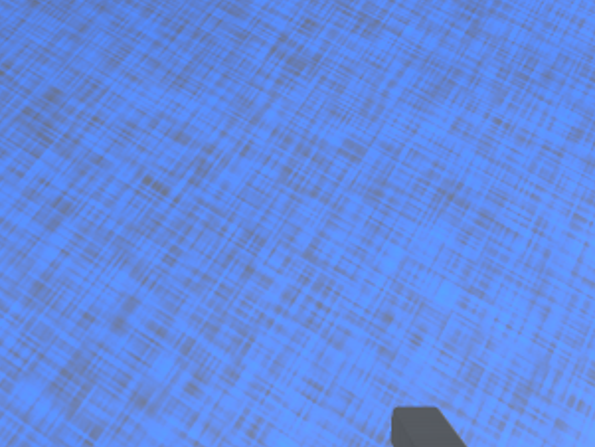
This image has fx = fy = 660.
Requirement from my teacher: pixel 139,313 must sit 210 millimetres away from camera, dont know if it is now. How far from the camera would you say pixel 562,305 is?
289 millimetres.
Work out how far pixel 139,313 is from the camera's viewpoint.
257 millimetres.
